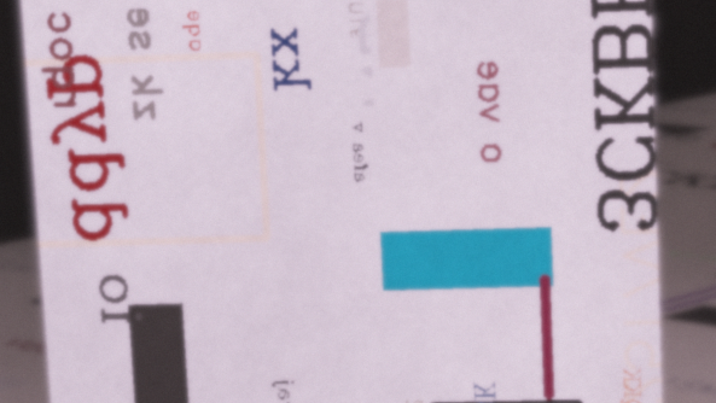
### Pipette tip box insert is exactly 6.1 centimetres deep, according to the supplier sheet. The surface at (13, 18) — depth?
93 centimetres.

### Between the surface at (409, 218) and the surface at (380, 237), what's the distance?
0.4 centimetres.

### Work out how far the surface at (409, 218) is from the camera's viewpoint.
32.1 centimetres.

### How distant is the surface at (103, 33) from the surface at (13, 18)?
61.6 centimetres.

